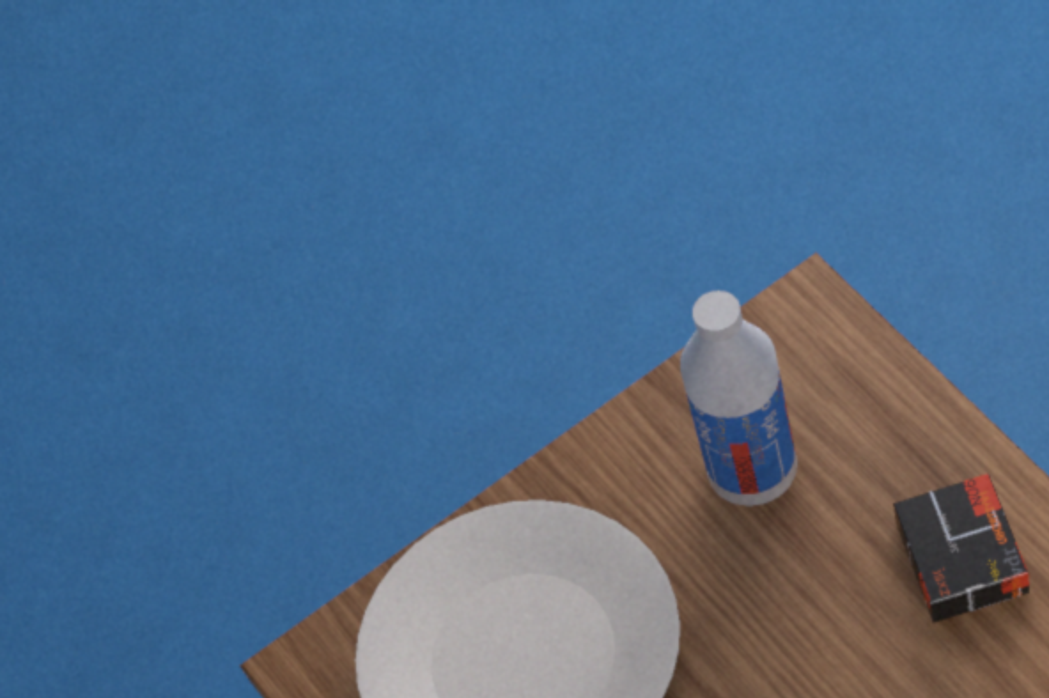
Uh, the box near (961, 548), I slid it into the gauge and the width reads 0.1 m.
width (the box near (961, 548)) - 0.1 m
